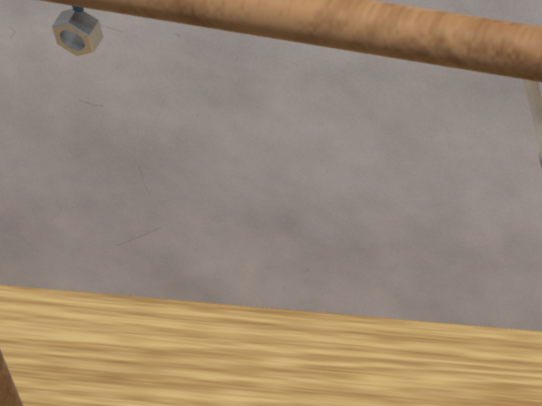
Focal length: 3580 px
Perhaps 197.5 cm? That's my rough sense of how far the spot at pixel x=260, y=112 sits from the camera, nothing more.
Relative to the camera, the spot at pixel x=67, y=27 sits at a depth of 80 cm.
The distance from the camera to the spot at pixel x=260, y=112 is 146.4 cm.
